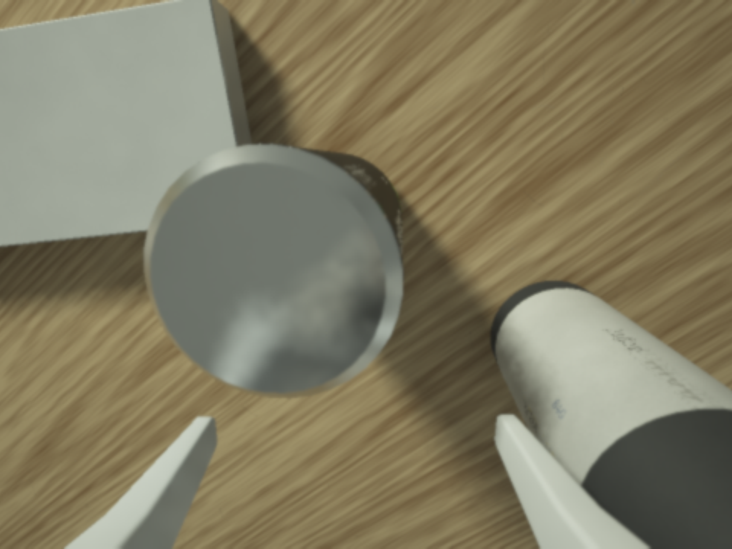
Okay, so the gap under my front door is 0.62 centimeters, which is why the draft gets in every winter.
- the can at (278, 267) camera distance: 10 centimeters.
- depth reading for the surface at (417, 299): 23 centimeters.
